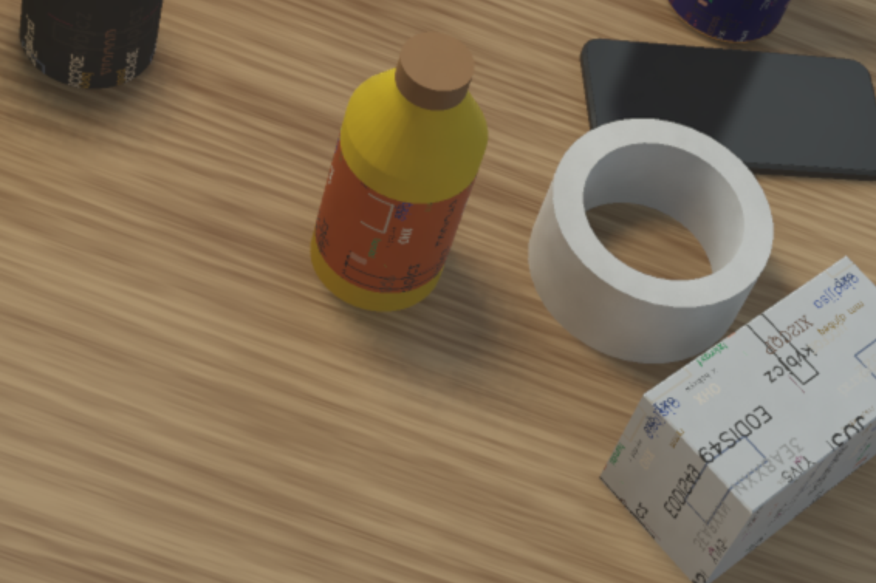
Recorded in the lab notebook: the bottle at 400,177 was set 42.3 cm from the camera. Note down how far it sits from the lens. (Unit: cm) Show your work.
Depth: about 42.3 cm, as given
No estimate is needed, so the answer is 42.3 cm.
